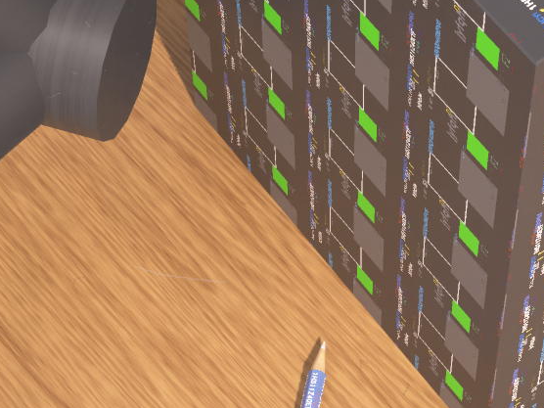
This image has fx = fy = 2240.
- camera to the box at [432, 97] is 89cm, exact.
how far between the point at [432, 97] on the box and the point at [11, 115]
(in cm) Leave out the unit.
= 22
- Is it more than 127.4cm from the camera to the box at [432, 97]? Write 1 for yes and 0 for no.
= 0
